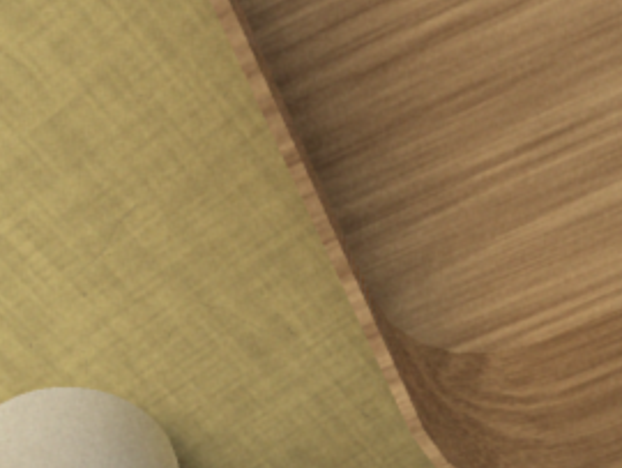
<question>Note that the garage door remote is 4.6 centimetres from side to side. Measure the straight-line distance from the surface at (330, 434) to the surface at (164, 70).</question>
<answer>10.2 centimetres</answer>
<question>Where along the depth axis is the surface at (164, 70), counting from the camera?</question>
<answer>22 centimetres</answer>
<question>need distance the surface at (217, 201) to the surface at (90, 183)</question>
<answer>2.7 centimetres</answer>
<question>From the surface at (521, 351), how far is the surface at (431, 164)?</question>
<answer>5.4 centimetres</answer>
